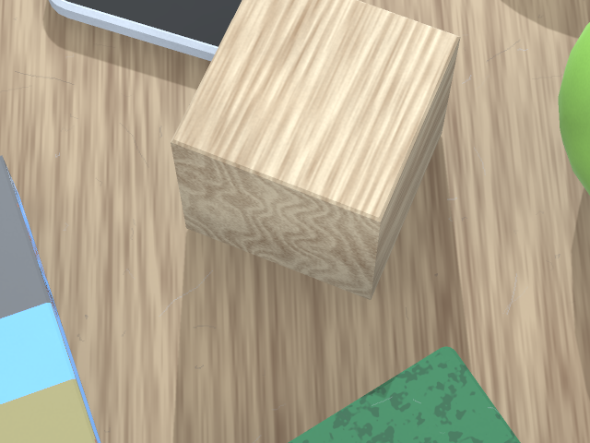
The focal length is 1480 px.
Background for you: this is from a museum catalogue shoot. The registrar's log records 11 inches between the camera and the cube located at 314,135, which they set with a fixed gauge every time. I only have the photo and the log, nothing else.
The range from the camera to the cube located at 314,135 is 11 inches.
